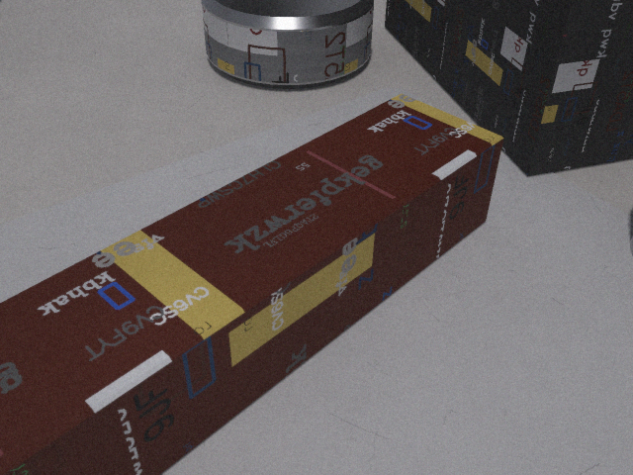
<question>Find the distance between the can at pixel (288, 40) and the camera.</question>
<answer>The can at pixel (288, 40) sits about 30.3 cm away.</answer>
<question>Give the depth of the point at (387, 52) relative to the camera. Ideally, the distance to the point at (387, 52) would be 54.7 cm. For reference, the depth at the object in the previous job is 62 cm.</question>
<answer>Maybe 35.7 cm.</answer>
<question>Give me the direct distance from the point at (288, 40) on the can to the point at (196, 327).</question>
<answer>They're about 18.6 cm apart.</answer>
